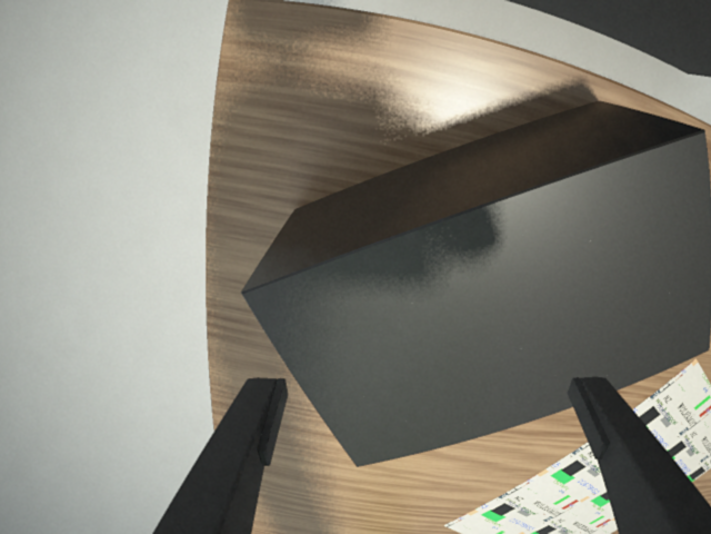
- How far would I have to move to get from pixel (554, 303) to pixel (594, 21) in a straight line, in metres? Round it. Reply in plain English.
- That's roughly 0.71 m.
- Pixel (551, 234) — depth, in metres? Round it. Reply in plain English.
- Roughly 0.14 m from the viewpoint.
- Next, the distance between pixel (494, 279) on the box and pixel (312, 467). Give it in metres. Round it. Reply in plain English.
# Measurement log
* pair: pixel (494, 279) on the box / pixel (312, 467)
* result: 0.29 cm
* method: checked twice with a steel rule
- That 0.29 cm doesn't fit this picture. I'd estimate 0.29 m.
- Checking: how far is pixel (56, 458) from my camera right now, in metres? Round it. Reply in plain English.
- Looks like 1.51 m.
